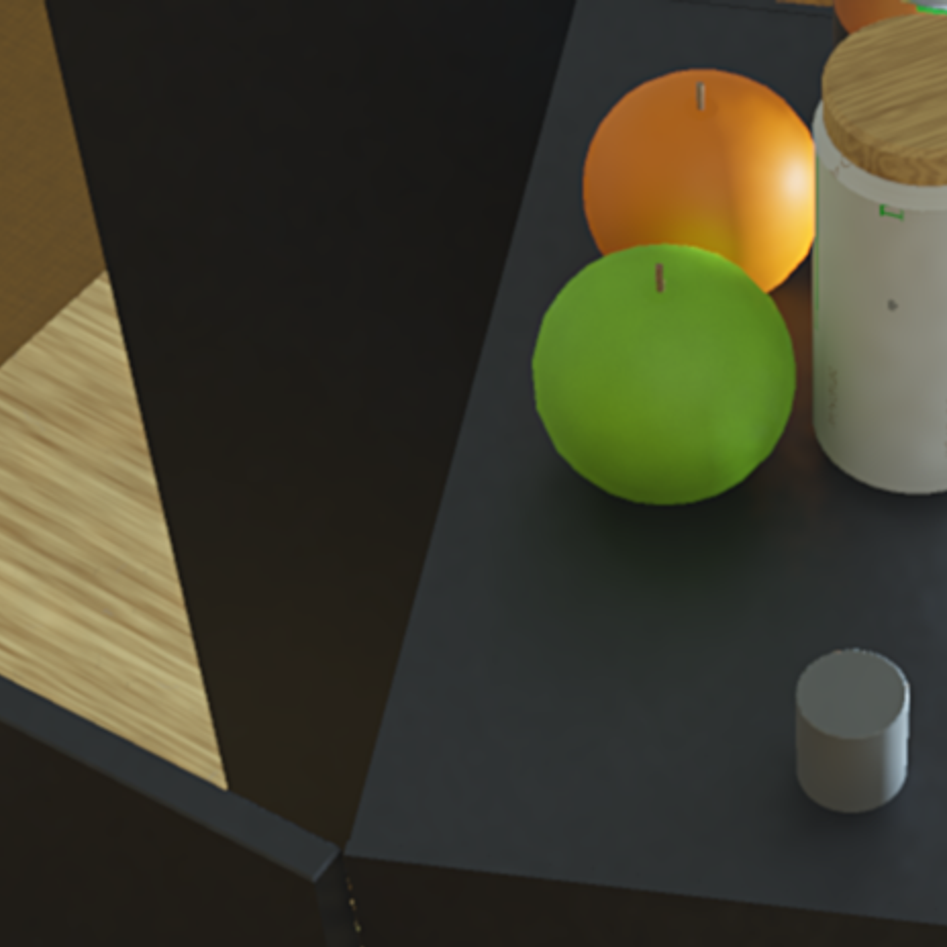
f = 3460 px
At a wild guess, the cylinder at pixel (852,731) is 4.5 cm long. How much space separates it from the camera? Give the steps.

Physical size ≈ 4.8 cm
Edge pixels: (852, 652), (852, 811)
Size in pixels = 811 - 652 = 159 px
Distance = focal length * physical size / size in pixels = 3460 * 4.8 / 159 = 104.5 cm
